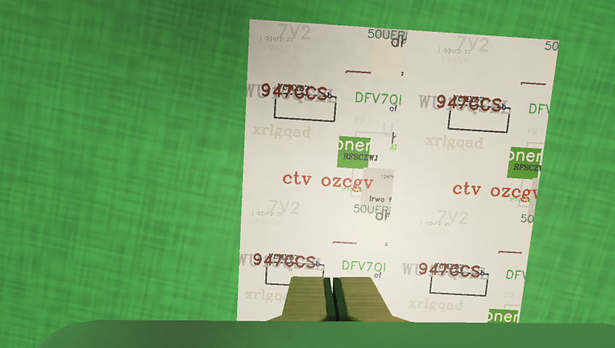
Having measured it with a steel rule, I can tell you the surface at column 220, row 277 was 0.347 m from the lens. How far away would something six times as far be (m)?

That would be 2.082 m.

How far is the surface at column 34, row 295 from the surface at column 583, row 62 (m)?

It comes to 0.422 m.

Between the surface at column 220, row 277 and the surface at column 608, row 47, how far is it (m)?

It comes to 0.314 m.

